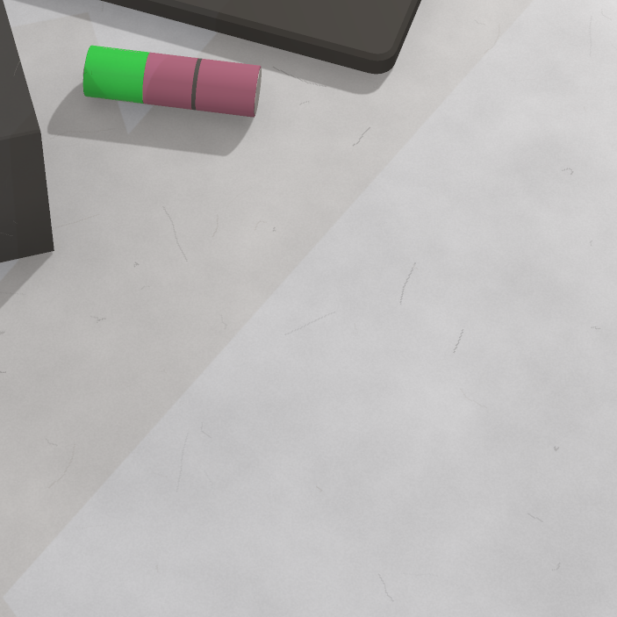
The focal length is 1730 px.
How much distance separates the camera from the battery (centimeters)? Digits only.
68.9
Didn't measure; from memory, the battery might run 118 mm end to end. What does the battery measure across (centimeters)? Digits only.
2.1
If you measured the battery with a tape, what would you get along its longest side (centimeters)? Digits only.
7.1
